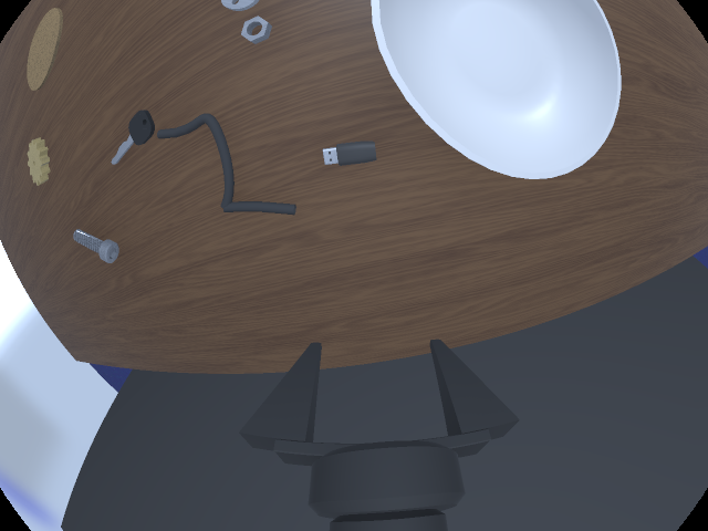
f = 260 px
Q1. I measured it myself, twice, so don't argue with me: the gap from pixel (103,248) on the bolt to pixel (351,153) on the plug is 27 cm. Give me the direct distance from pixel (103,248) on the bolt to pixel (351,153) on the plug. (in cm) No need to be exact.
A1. 27 cm

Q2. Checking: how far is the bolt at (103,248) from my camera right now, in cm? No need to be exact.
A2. 18 cm

